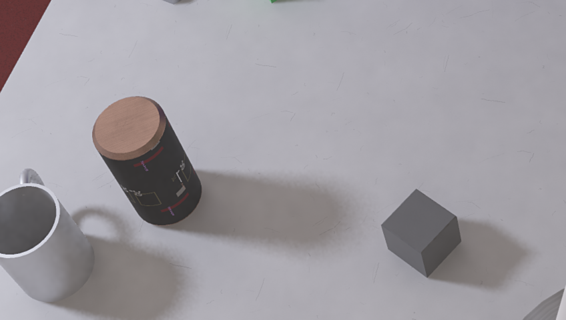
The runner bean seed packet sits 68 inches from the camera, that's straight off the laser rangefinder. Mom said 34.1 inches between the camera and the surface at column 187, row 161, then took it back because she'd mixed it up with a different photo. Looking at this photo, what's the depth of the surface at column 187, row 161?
about 41 inches
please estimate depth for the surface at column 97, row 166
about 44.3 inches
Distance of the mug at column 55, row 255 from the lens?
about 39.4 inches
